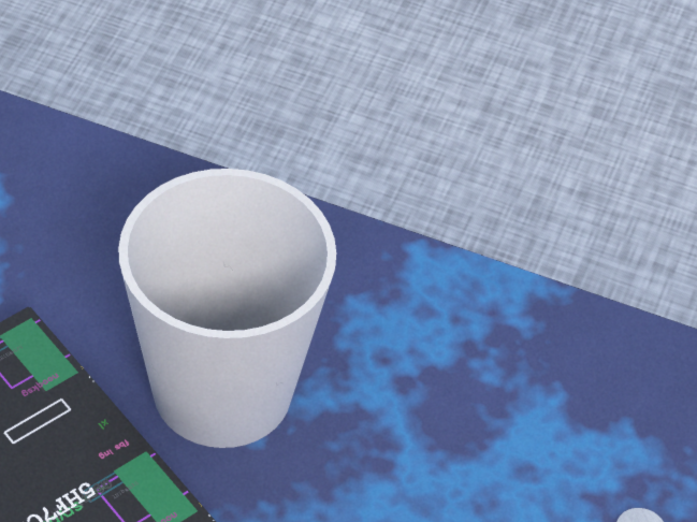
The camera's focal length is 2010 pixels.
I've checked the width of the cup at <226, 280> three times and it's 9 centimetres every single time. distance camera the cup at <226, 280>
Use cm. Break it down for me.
True size: about 9.0 cm (as stated)
Endpoints: (122, 272), (311, 335)
Apparent size = sqrt((311 - 122)^2 + (335 - 272)^2) = 199 px
Distance = focal length * true size / apparent size = 2010 * 9.0 / 199 = 90.9 cm
